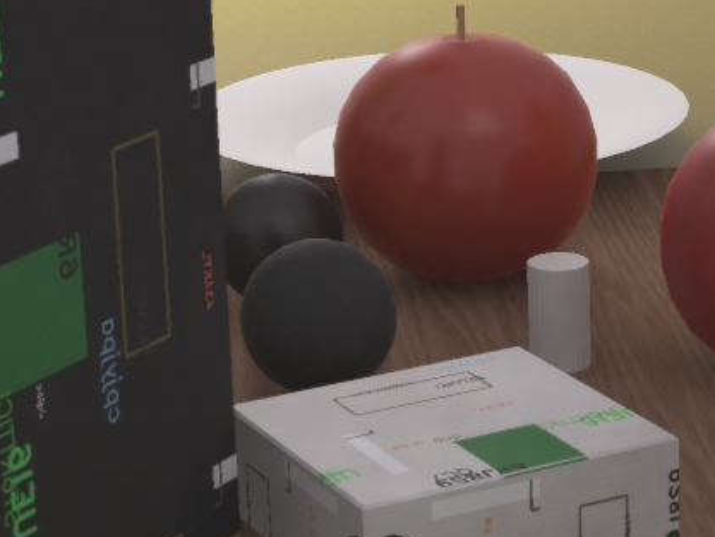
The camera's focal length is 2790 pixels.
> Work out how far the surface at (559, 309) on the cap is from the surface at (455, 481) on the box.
0.149 m.
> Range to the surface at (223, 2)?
1.249 m.
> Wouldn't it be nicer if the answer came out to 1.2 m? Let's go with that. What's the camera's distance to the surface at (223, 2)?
1.249 m.
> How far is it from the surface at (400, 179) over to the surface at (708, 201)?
0.117 m.
